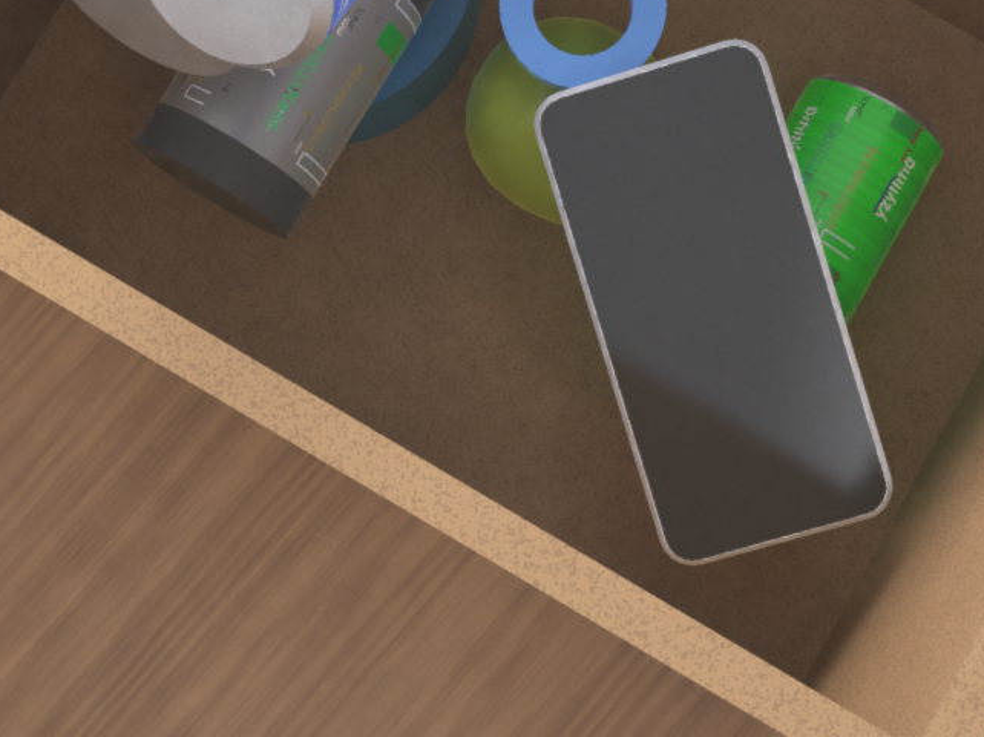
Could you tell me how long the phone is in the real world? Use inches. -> 6.1 inches.
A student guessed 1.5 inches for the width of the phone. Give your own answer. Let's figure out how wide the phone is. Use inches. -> 2.9 inches.
